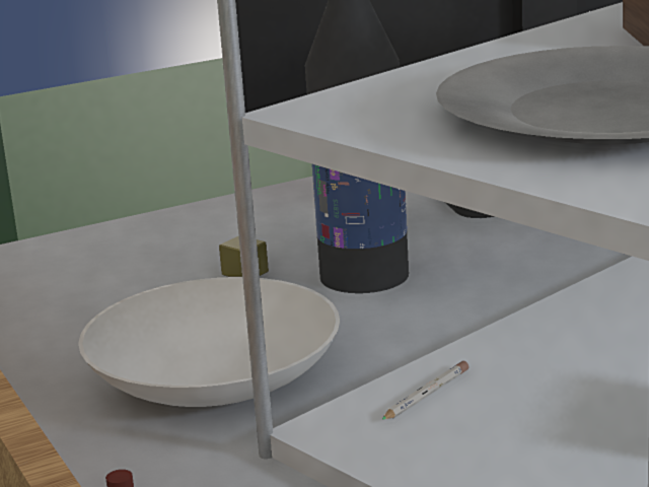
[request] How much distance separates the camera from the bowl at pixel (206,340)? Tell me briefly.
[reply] About 109 centimeters.
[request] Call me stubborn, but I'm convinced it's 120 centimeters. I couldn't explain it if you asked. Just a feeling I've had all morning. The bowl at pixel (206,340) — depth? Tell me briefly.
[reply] Looks like 109 centimeters.
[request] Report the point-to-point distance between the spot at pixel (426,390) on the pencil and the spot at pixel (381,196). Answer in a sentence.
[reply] That's roughly 24 centimeters.
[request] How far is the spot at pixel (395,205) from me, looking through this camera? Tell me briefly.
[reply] Close to 115 centimeters.
